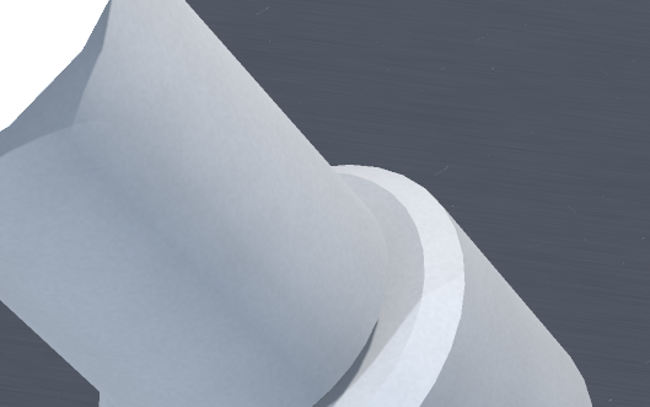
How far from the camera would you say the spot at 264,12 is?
Depth: 206.9 cm.
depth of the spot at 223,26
Close to 205.5 cm.
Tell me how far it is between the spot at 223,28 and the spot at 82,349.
Estimated: 169.5 cm.
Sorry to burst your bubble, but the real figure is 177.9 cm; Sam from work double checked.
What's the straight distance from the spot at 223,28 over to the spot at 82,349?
Straight line: 177.9 cm.
